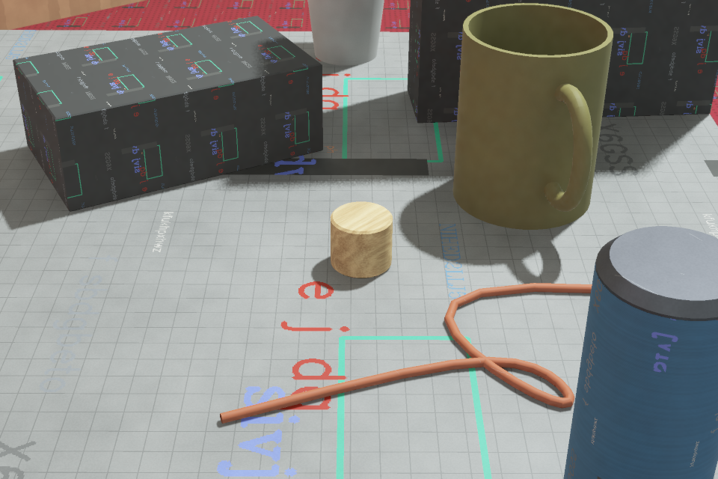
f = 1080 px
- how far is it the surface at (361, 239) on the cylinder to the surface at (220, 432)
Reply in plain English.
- I get 0.14 metres.
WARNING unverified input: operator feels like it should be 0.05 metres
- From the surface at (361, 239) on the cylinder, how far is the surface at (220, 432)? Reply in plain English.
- About 0.14 metres, straight-line.
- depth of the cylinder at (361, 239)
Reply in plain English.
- The cylinder at (361, 239) sits about 0.572 metres away.
